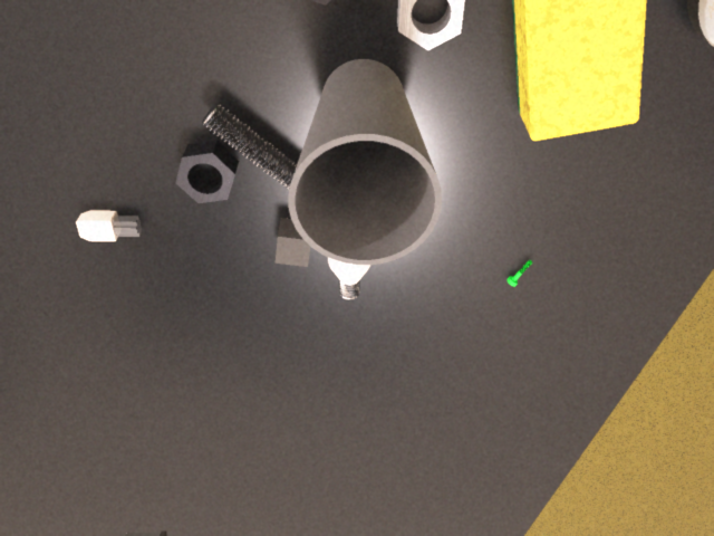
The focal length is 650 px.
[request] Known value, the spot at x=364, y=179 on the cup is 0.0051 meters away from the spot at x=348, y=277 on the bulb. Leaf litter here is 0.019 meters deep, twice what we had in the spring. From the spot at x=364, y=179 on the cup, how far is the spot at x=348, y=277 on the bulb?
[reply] About 0.089 meters, going by the photo. Is 0.0051 meters a typo?
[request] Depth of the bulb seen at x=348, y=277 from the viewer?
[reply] 0.424 meters
